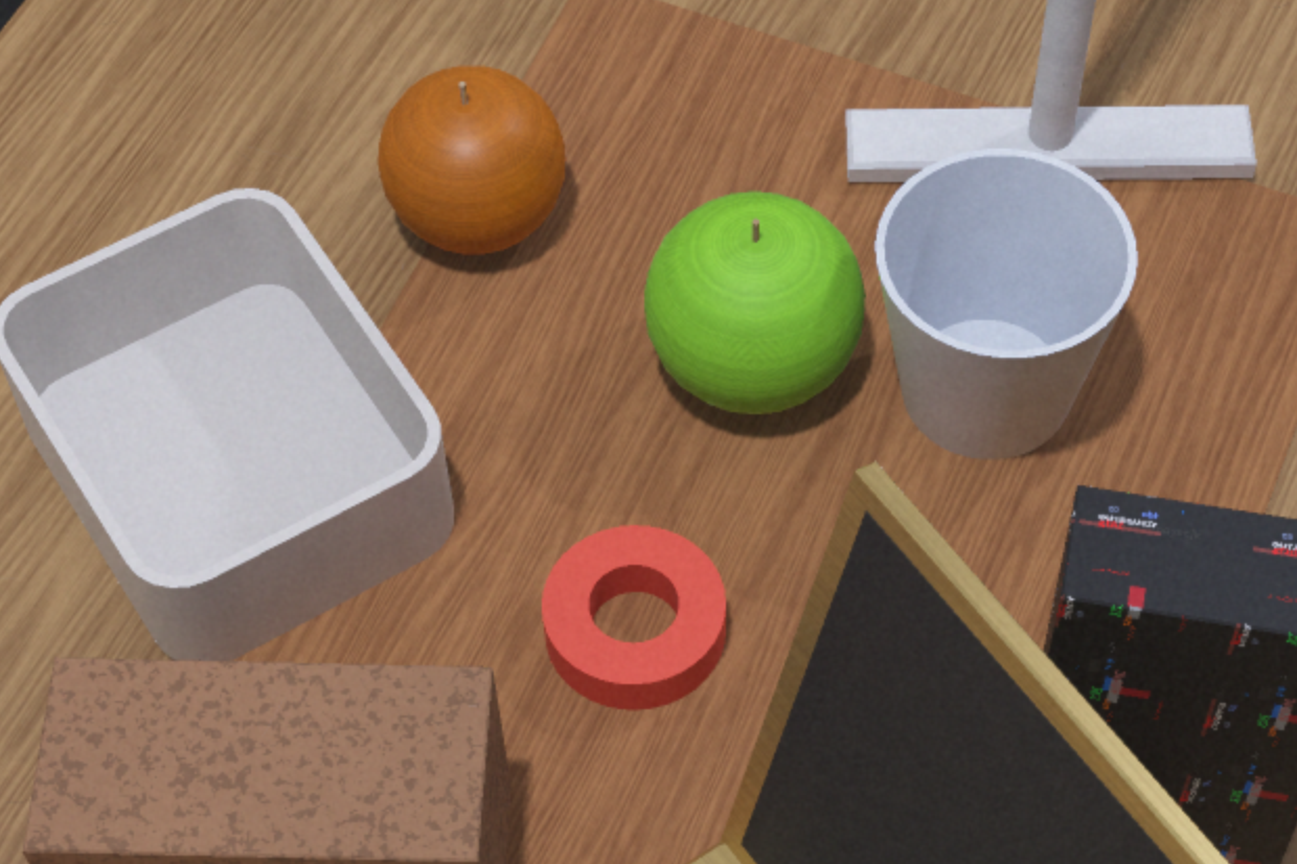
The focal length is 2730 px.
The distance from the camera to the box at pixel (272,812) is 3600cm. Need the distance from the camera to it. 3600cm can't be right. It looks like about 84.9cm.
